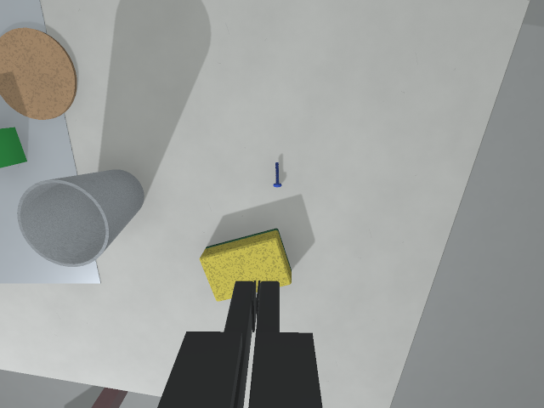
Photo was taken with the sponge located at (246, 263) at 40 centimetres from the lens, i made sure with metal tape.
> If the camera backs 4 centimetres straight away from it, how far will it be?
44 centimetres
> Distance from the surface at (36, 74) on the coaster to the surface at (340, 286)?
~44.2 centimetres
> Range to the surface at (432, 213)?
~40.2 centimetres
